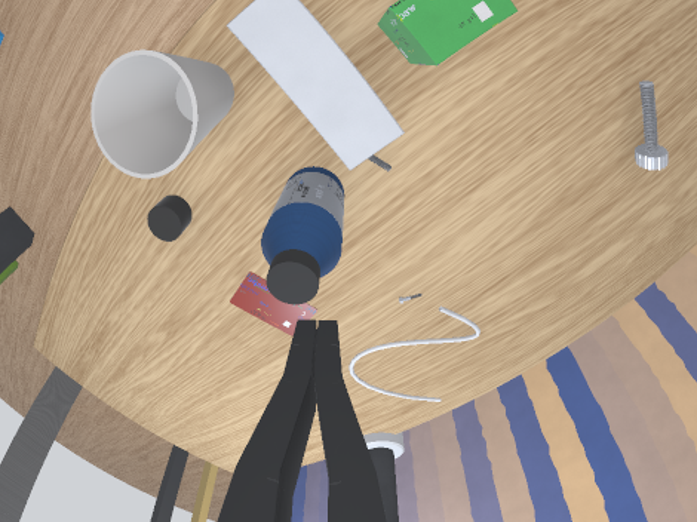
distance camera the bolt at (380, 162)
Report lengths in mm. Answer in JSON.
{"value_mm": 272}
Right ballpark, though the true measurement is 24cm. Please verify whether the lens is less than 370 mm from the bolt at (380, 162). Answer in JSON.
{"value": true}
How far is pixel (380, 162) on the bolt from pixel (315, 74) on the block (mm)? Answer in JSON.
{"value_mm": 92}
